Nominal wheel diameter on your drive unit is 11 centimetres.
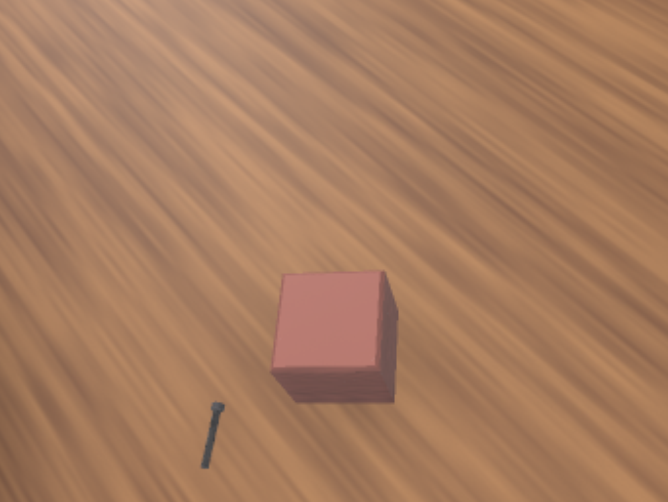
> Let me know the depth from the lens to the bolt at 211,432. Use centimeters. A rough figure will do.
roughly 25 centimetres
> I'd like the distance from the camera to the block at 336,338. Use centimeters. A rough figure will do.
roughly 23 centimetres
